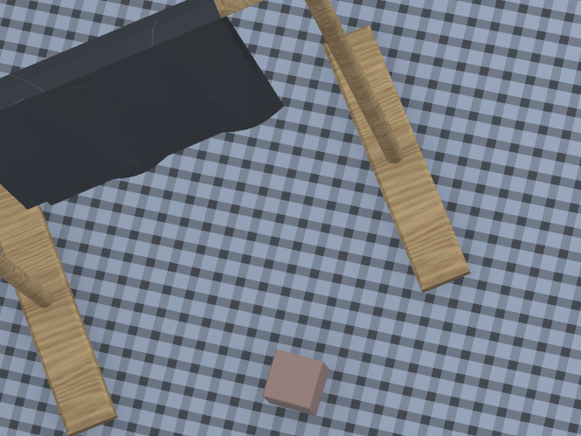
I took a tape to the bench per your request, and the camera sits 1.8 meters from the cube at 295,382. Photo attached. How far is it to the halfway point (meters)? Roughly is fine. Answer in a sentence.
It works out to 0.9 meters.

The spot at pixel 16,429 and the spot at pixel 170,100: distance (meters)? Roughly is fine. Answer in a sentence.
The segment joining the spot at pixel 16,429 and the spot at pixel 170,100 has a length of 0.4 meters.

